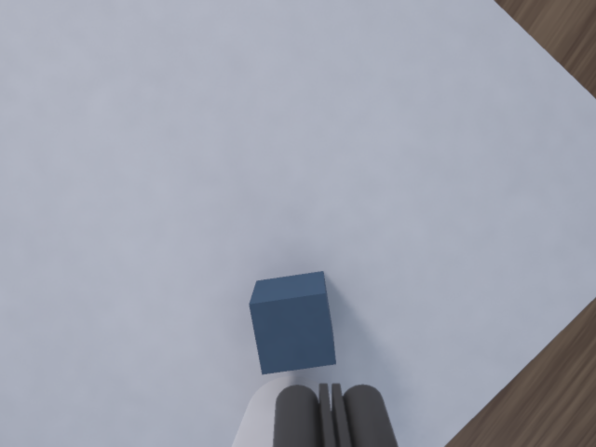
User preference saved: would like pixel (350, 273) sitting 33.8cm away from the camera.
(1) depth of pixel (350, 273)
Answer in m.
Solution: Relative to the camera, pixel (350, 273) sits at a depth of 0.253 meters.
